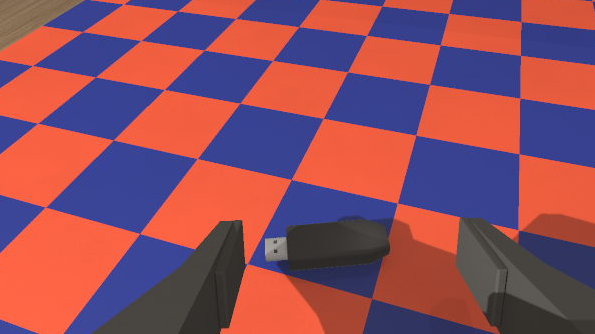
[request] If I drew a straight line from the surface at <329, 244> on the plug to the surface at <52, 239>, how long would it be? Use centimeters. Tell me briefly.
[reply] The distance is about 9.4 cm.
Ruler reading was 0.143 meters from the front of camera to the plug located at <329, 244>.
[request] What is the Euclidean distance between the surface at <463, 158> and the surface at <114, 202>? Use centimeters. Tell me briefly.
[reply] Straight line: 13.2 cm.
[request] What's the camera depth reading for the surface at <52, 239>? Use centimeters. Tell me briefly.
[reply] That's 15.8 cm.
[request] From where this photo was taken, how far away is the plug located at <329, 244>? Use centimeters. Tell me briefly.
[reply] That's 14.3 cm.
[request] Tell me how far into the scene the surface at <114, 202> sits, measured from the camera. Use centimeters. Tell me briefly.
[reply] It's 17 cm away.
